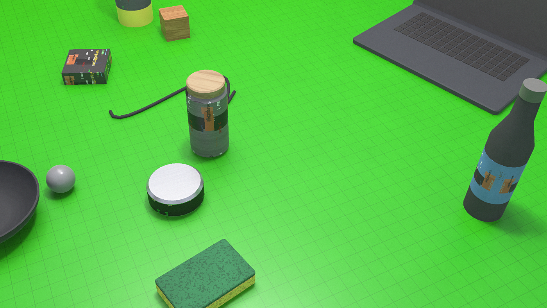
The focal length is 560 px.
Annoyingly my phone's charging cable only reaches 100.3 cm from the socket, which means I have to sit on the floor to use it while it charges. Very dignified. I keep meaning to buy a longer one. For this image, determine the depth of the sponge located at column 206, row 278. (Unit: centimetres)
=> roughly 72 cm
